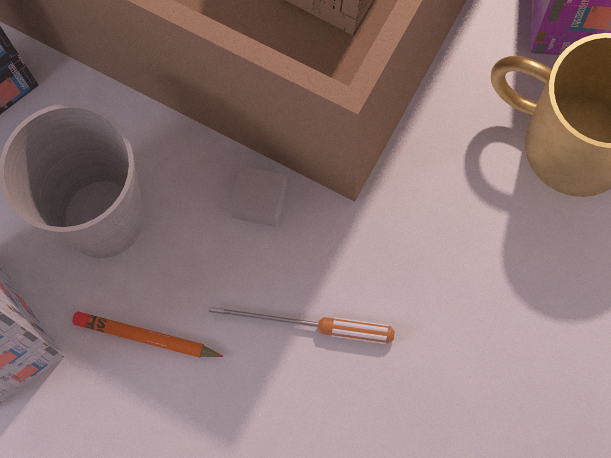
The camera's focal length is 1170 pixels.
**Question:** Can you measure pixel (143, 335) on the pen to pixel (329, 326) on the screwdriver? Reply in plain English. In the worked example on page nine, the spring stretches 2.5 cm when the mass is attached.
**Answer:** The Euclidean distance from pixel (143, 335) on the pen to pixel (329, 326) on the screwdriver measures 12.5 cm.

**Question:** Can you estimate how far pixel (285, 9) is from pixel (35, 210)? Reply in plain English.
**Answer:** The 3D distance between pixel (35, 210) and pixel (285, 9) comes to 24.1 cm.

